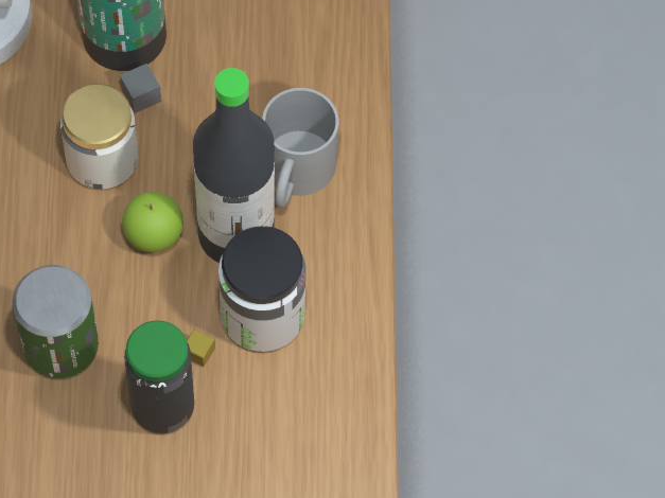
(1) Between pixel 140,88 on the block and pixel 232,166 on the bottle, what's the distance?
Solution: 0.27 meters
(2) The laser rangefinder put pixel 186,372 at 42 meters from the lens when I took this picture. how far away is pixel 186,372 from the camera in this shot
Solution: I think there's been a mix-up: it looks like 2.12 meters, not 42 meters.
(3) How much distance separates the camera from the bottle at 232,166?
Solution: 2.12 meters
